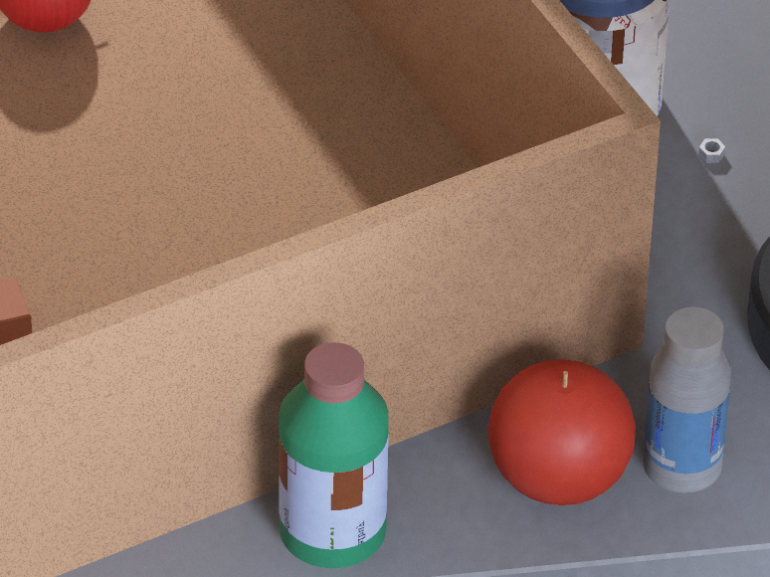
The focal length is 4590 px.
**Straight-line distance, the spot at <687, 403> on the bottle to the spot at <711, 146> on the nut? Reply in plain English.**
0.27 m or so.

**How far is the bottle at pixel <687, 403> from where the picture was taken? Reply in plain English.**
About 2.37 m from the camera.

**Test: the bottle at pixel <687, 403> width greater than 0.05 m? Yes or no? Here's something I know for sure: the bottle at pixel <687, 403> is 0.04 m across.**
No.

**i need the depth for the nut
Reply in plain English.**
The camera is 2.53 m from the nut.

